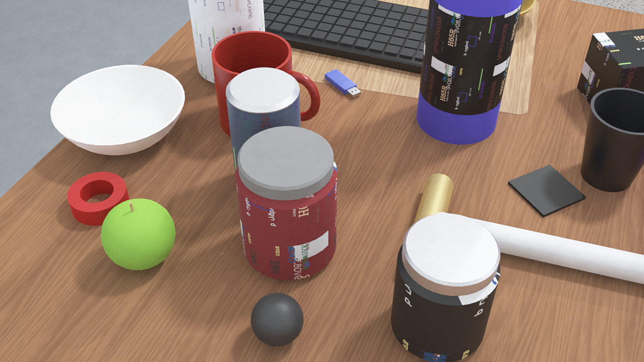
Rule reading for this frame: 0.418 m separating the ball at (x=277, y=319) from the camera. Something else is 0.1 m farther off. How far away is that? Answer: 0.518 m
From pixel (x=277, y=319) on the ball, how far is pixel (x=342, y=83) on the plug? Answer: 0.269 m
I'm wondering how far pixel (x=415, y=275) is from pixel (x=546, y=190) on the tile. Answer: 0.19 m
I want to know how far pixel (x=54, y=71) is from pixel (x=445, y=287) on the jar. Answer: 1.473 m
